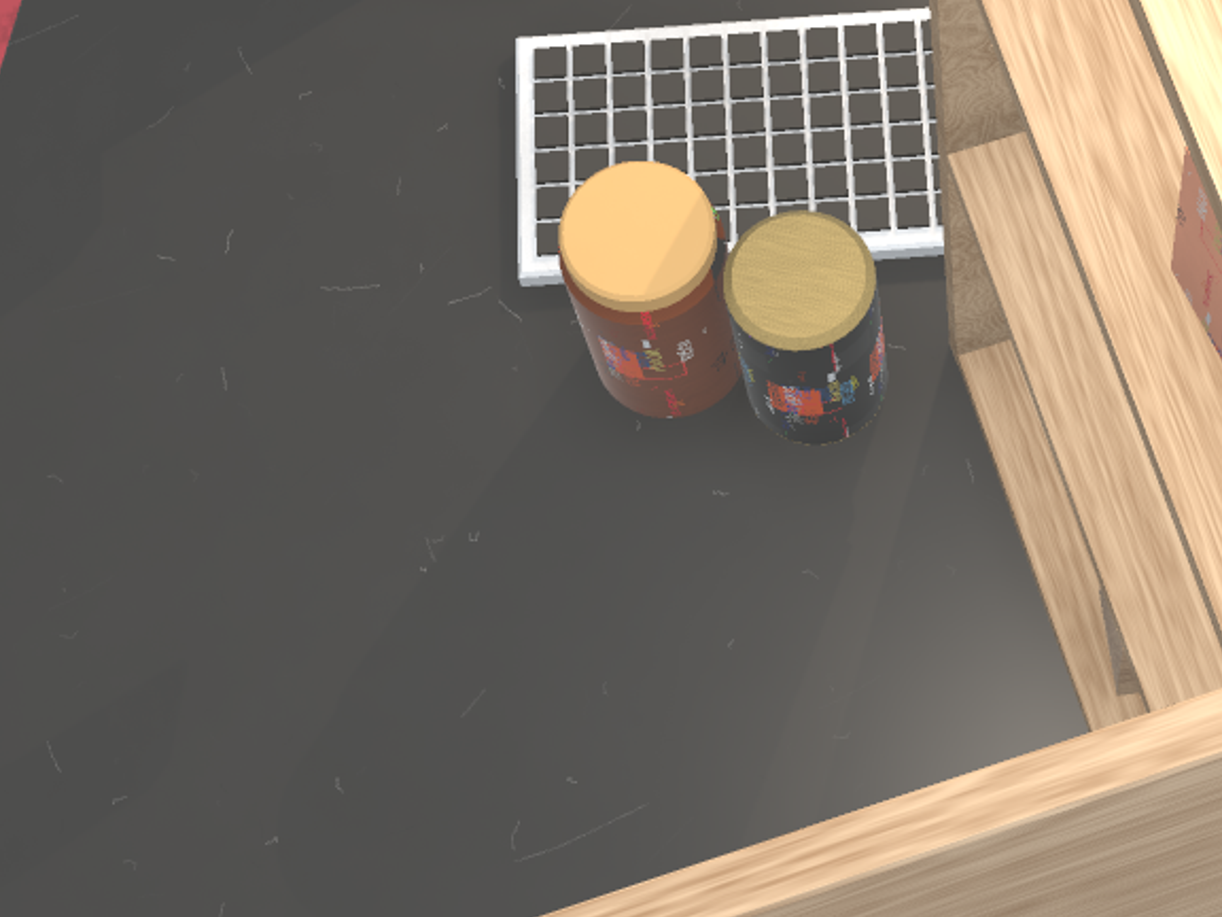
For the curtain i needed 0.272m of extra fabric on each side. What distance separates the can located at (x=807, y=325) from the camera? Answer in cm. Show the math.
True span ≈ 6.2 cm
Endpoints: (735, 336), (879, 318)
Span in pixels = √((879 − 735)² + (336 − 318)²) = 145 px
Focal length ≈ 2750 px
Distance from the camera = focal length × true span ÷ span in pixels = 2750 × 6.2 ÷ 145 = 117.6 cm
